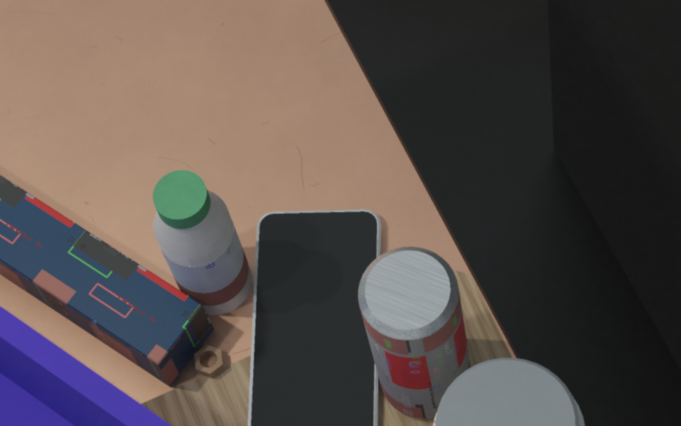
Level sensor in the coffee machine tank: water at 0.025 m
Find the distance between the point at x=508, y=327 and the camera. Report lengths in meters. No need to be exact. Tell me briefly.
2.2 m, roughly.
